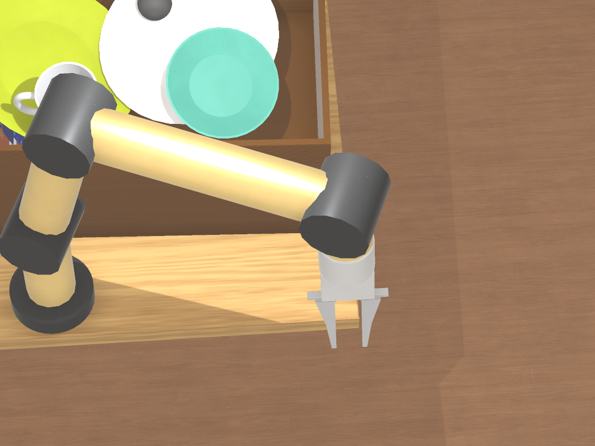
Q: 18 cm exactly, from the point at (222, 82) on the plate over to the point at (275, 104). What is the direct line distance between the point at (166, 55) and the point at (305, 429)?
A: 96 cm
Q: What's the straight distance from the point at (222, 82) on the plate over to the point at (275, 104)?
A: 18 cm
